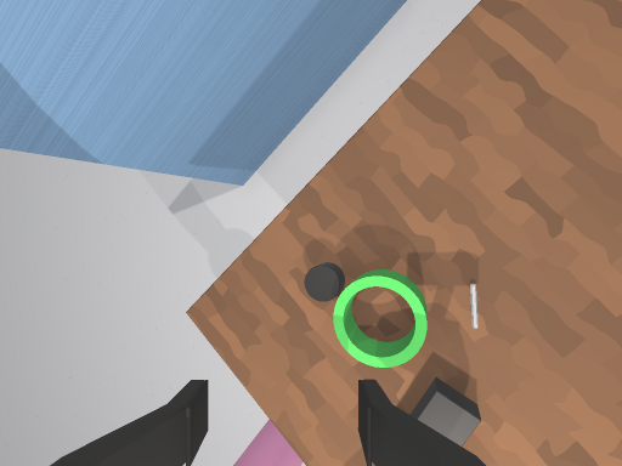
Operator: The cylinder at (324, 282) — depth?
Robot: 42.1 cm
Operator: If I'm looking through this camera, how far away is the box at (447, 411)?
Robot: 37.9 cm
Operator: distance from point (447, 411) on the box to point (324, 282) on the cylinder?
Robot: 18.7 cm
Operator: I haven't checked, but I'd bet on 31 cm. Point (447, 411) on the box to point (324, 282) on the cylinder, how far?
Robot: 18.7 cm
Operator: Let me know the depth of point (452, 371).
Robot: 40.9 cm
